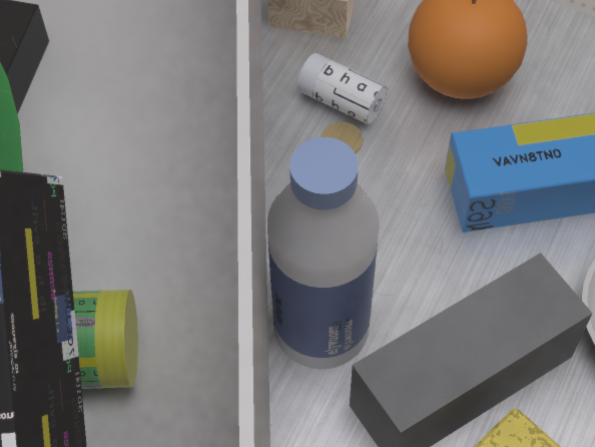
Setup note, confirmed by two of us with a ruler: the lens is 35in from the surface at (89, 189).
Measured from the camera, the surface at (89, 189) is 35in away.
